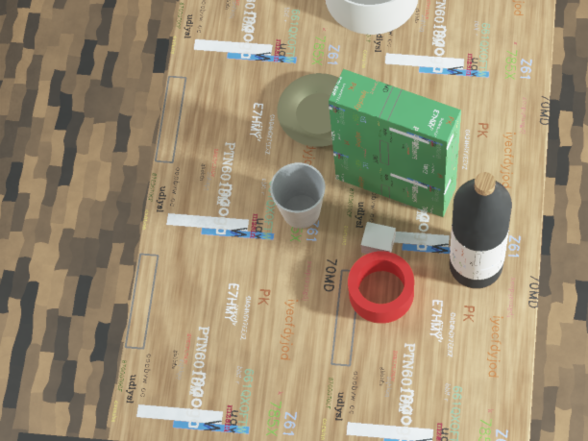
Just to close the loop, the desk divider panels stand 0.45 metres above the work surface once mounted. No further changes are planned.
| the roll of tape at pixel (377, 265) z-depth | 2.53 metres |
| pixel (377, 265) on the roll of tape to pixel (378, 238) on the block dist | 0.04 metres |
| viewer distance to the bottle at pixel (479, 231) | 2.33 metres |
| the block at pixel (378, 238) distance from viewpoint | 2.54 metres |
